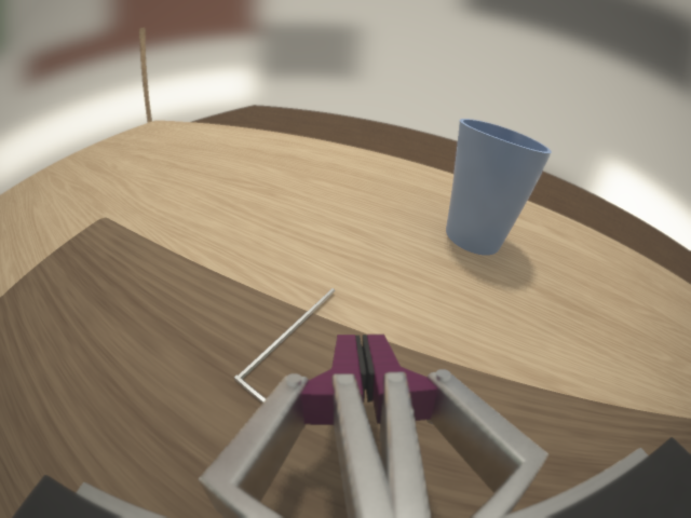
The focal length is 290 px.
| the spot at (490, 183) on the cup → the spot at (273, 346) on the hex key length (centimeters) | 18 |
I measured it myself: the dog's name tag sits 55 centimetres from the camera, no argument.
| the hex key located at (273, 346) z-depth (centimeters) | 15 |
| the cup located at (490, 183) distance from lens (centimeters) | 19 |
